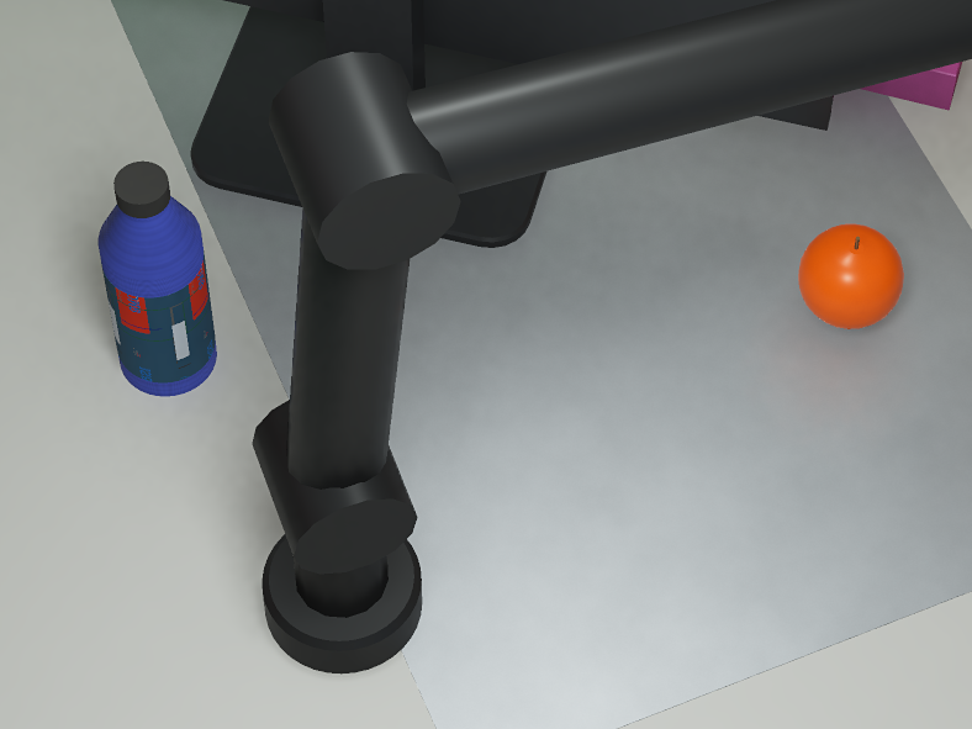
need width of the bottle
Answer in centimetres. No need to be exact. 6 cm
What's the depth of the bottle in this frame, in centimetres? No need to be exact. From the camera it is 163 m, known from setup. Roughly 163 cm. The 163 m figure must have the wrong number or unit.
